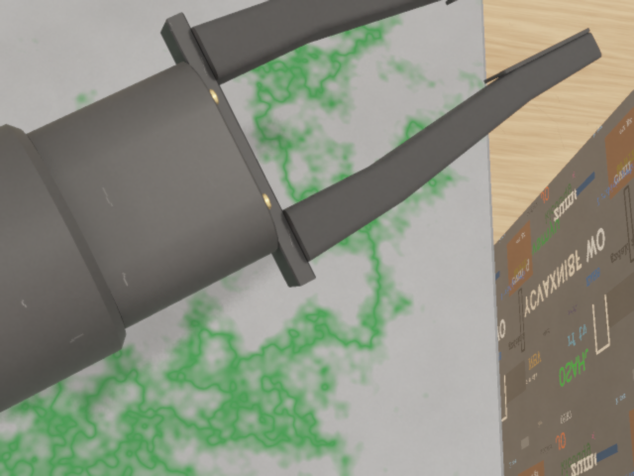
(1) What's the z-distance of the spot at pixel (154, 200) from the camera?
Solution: It's roughly 331 mm from the lens.
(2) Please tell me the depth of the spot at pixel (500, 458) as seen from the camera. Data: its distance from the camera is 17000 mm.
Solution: It looks closer to 516 mm, so I'd double-check that 17000 mm.
